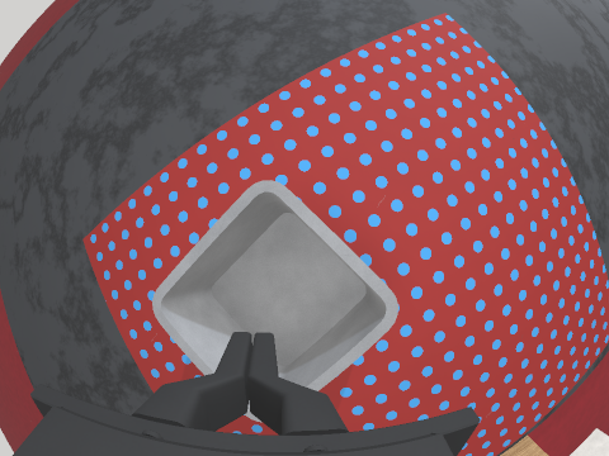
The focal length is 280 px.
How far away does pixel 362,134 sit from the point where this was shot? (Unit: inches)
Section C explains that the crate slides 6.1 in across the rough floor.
The distance from the camera to pixel 362,134 is 8.3 in.
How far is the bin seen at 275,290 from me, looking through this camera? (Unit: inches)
The depth at the bin seen at 275,290 is 8 in.
